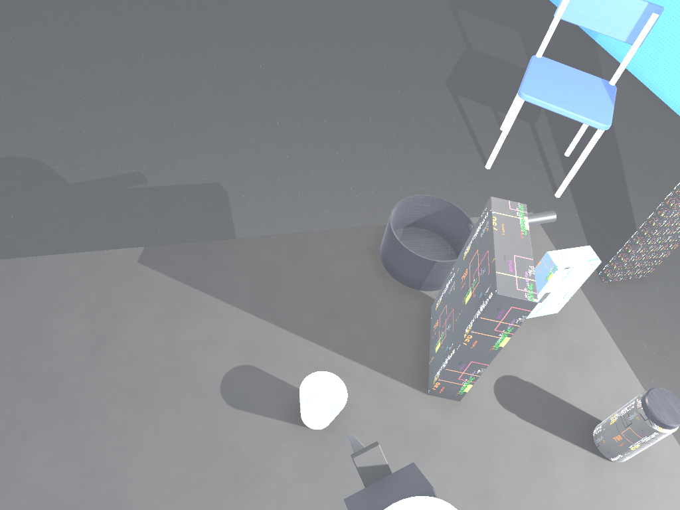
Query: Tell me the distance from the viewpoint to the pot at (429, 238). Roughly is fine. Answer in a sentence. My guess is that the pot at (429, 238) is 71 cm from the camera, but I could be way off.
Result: The z-distance from the camera to the pot at (429, 238) is 114 cm.
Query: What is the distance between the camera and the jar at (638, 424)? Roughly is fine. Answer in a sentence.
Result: The jar at (638, 424) has a depth from the camera of 82 cm.
